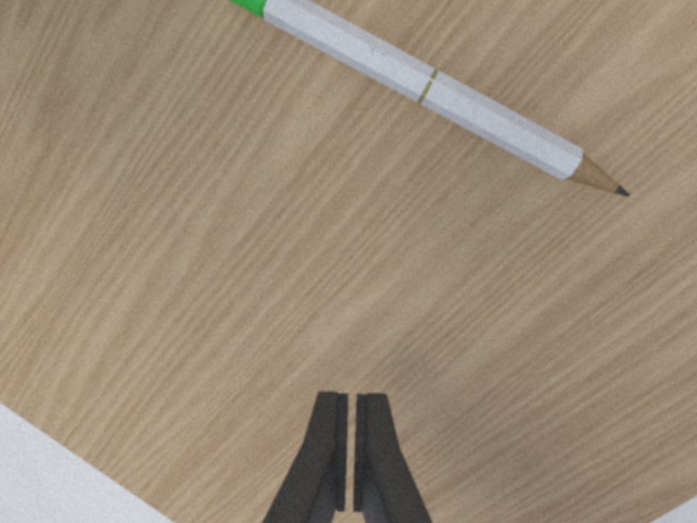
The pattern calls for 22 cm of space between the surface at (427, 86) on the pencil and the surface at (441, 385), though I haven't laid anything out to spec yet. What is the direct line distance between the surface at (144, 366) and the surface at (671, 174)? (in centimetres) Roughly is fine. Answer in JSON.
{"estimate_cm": 18}
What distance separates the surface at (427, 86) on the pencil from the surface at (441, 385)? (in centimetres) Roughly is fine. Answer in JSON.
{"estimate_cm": 10}
